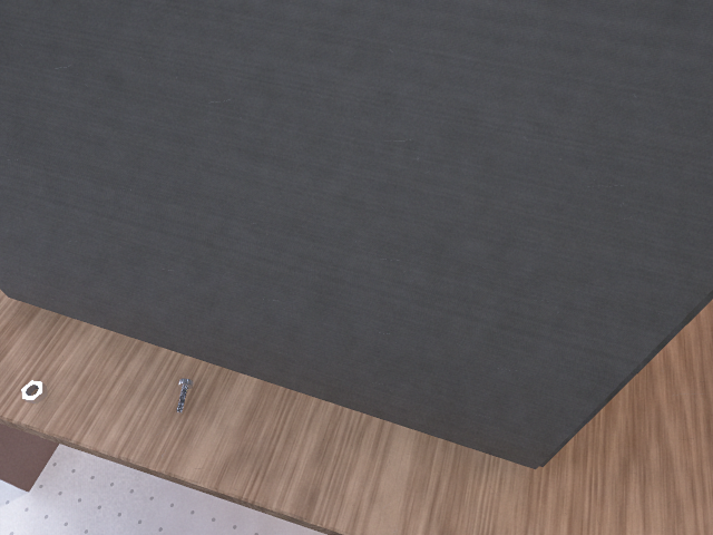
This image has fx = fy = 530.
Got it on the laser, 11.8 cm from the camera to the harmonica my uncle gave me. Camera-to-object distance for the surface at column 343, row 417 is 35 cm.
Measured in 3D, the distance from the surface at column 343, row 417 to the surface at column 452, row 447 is 7.3 cm.
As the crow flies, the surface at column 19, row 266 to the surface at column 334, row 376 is 22.1 cm.
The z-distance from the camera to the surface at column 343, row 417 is 35 cm.
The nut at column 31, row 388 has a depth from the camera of 35.9 cm.
